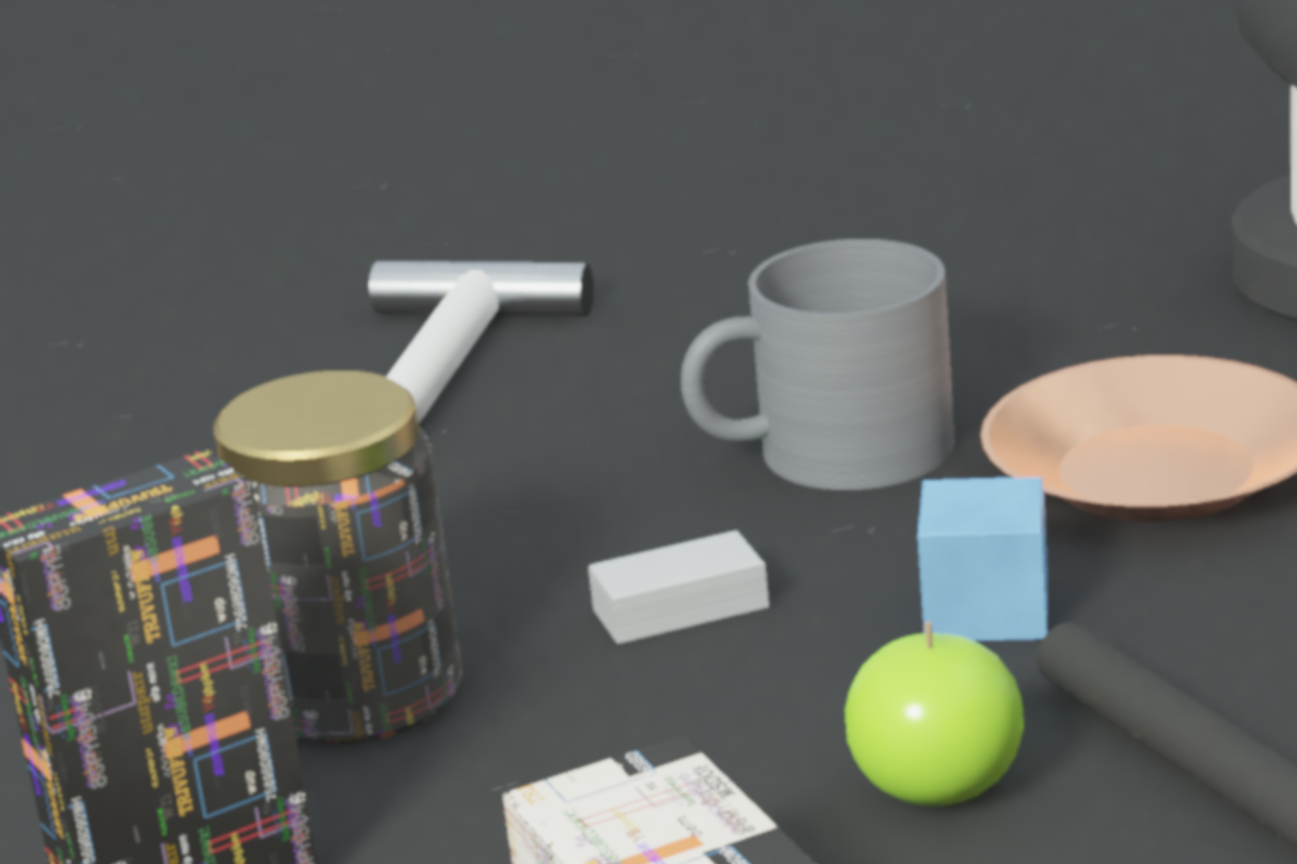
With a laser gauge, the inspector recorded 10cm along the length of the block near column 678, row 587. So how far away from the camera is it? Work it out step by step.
Physical size ≈ 10.0 cm (given)
Edges: (593, 607), (763, 567)
Size in pixels = sqrt((763 - 593)^2 + (607 - 567)^2) = 175 px
Focal length ≈ 3290 px
Distance from the camera = focal length * physical size / size in pixels = 3290 * 10.0 / 175 = 188.0 cm
